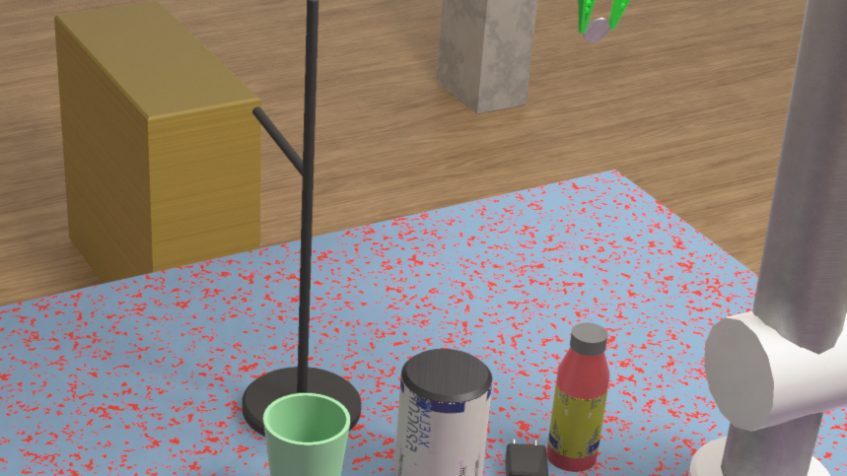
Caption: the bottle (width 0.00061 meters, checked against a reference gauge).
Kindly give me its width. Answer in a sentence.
About 0.04 meters, going by the photo. Is 0.00061 meters a typo?
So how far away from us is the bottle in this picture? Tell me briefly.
Approximately 1.33 meters.
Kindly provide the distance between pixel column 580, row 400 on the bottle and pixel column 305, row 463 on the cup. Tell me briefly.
Close to 0.25 meters.
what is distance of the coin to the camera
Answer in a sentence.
The coin sits about 1.43 meters away.
